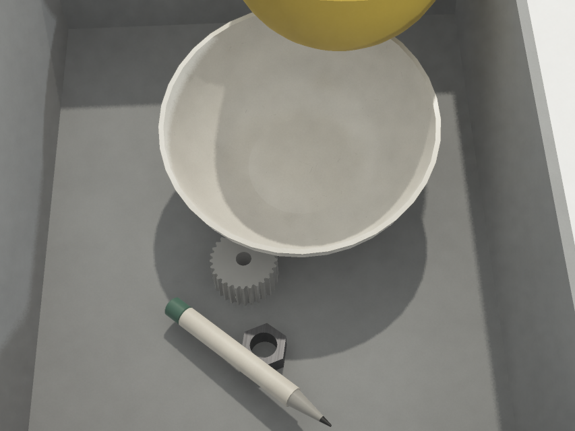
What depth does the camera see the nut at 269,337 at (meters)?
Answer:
That's 0.649 m.
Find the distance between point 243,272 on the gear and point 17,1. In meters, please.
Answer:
Close to 0.215 m.
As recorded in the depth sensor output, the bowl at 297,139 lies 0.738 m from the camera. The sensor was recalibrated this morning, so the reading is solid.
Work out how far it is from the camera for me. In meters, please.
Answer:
Depth: 0.738 m.
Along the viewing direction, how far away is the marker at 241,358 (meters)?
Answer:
The depth is 0.651 m.
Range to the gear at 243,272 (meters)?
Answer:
That's 0.685 m.
